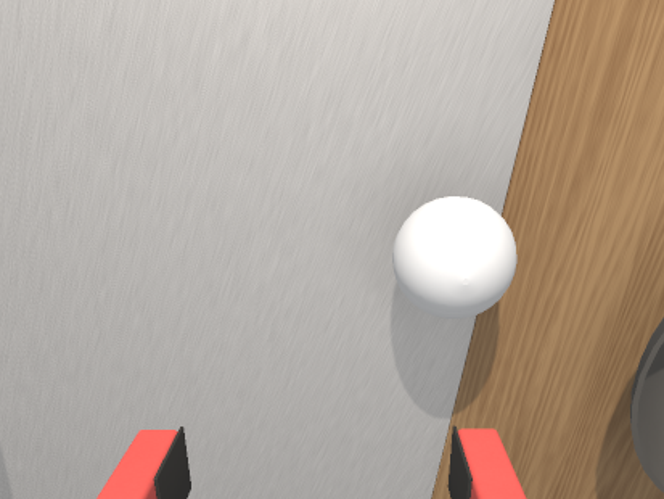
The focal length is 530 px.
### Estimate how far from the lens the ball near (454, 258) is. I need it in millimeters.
218 mm.

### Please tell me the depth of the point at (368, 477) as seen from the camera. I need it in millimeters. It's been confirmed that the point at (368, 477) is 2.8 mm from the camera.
About 329 mm, going by the photo. Is 2.8 mm a typo?

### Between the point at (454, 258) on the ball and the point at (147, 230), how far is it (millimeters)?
158 mm.

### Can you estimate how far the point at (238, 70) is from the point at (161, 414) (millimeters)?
201 mm.

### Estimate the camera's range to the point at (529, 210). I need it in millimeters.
266 mm.

